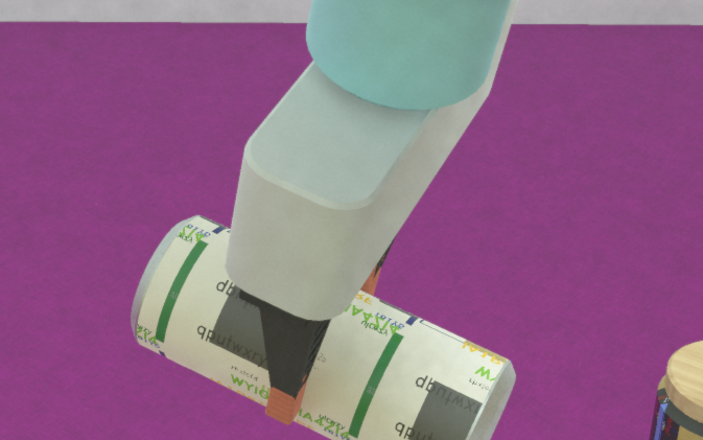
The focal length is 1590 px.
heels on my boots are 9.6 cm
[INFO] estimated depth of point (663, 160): 292.7 cm.
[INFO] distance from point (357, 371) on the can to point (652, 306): 203.1 cm.
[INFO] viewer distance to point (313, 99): 45.7 cm.
